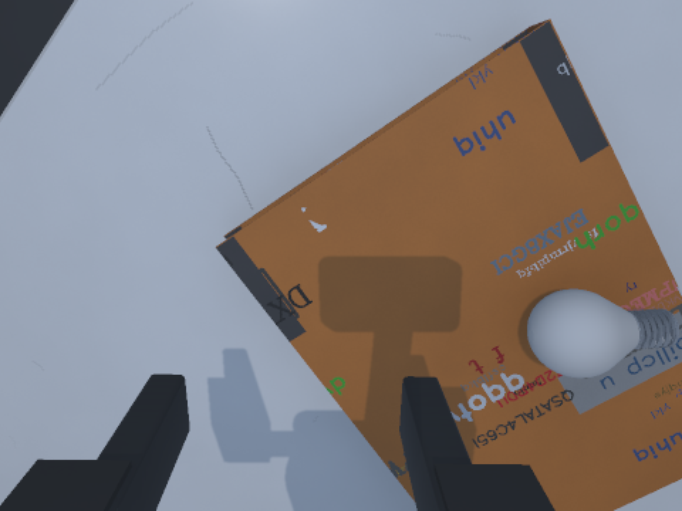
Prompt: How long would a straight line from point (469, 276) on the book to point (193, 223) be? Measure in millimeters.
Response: Approx. 110 millimeters

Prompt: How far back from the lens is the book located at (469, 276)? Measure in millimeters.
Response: Approx. 179 millimeters

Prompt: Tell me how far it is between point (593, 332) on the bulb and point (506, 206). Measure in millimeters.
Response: Approx. 51 millimeters

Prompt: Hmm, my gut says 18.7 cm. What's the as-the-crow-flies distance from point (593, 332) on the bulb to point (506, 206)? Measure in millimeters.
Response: Approx. 51 millimeters

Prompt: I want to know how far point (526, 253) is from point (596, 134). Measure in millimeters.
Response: Approx. 47 millimeters

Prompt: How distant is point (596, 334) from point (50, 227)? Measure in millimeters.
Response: Approx. 205 millimeters

